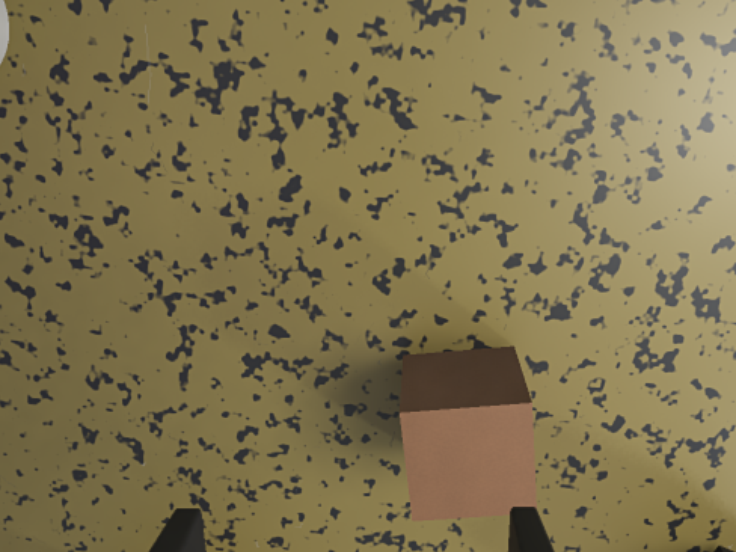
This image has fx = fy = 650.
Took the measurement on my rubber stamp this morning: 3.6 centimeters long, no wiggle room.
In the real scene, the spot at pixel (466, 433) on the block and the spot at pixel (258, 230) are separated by 9 centimeters, point to point.
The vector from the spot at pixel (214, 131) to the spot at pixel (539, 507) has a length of 17.2 centimeters.
